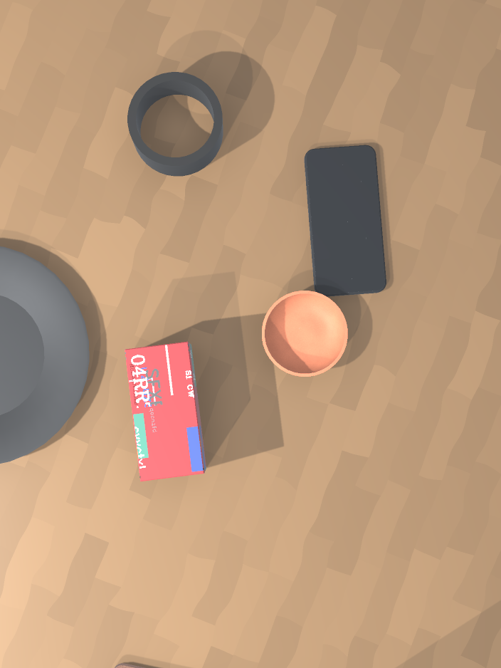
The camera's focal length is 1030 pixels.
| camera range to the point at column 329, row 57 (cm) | 105.9 |
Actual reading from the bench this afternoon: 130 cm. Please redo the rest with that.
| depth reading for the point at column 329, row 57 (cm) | 130 |
